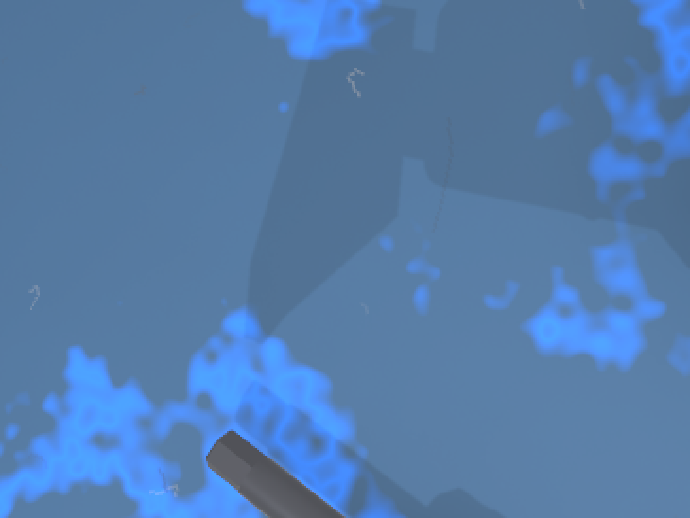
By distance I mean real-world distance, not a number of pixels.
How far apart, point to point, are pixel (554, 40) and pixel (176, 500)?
13.3 cm.

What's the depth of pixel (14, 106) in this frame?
25 cm.

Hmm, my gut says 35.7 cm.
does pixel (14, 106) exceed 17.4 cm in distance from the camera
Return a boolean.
True

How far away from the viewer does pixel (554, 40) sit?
21.1 cm.

